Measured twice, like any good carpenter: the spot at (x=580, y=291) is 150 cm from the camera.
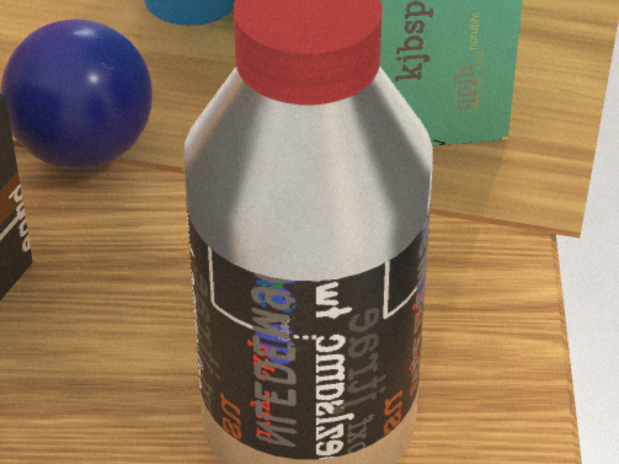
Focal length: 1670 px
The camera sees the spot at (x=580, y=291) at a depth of 150 cm.
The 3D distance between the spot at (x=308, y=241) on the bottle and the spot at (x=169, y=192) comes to 14.5 cm.
